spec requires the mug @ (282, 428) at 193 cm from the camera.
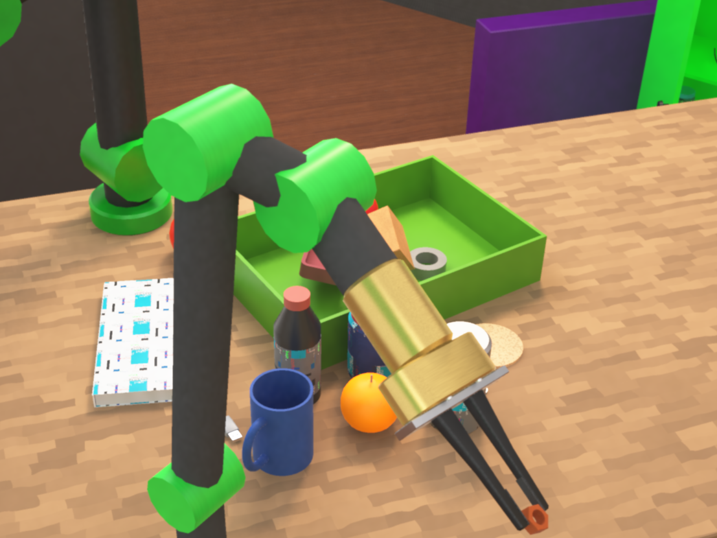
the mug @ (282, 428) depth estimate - 110 cm
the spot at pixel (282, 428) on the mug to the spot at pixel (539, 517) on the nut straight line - 48 cm
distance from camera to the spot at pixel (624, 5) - 318 cm
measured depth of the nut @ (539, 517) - 67 cm
